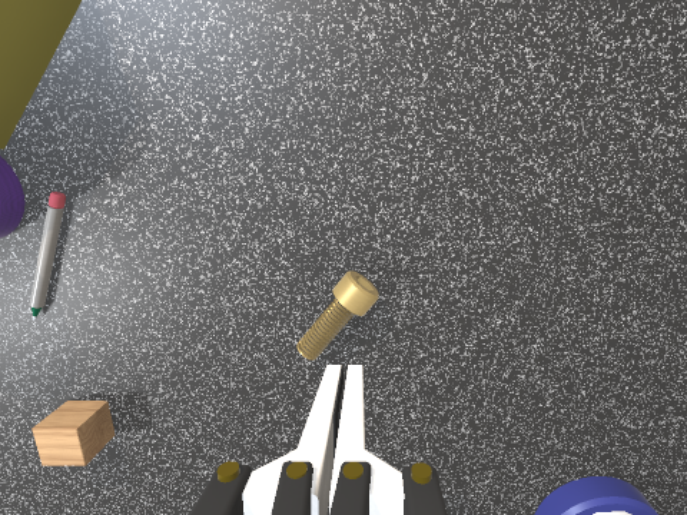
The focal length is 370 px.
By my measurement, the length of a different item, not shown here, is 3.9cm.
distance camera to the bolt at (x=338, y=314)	22cm
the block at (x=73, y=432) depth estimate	25cm
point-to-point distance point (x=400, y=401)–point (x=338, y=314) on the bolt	9cm
